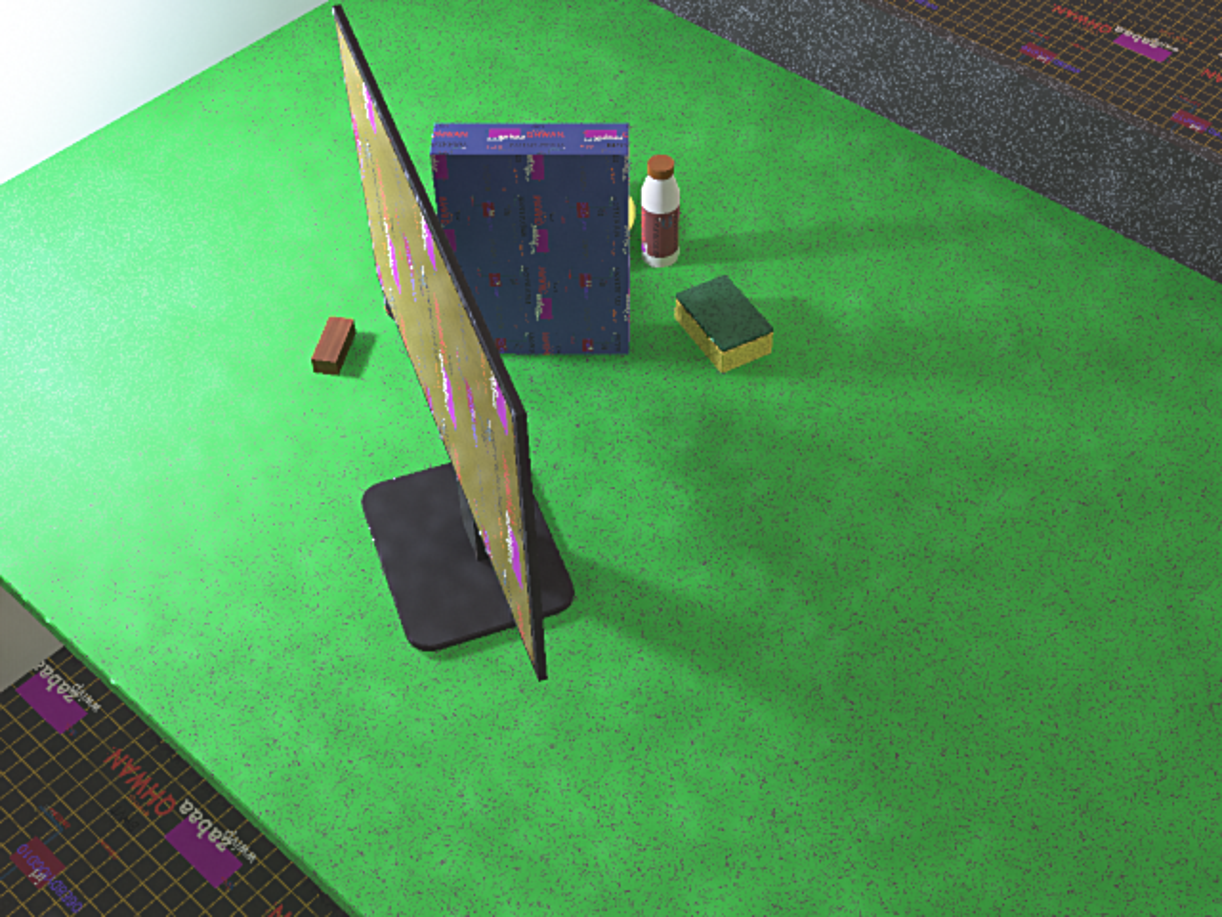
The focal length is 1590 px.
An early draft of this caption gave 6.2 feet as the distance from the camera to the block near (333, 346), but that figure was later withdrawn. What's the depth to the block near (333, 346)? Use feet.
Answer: I'd estimate 5.8 feet.
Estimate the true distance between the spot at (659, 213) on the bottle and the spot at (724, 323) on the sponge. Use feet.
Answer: Around 0.5 feet, point to point.
